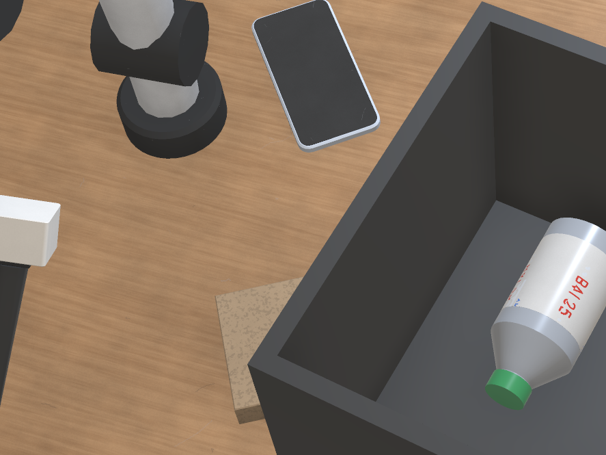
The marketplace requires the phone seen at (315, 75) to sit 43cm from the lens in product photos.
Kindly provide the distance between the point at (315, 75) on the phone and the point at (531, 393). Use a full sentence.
The 3D distance between the point at (315, 75) on the phone and the point at (531, 393) comes to 33cm.

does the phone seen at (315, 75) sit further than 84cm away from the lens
yep

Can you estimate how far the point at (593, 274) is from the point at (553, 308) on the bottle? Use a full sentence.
The Euclidean distance from the point at (553, 308) on the bottle to the point at (593, 274) measures 4cm.

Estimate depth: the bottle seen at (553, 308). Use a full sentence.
The distance from the camera to the bottle seen at (553, 308) is 112cm.

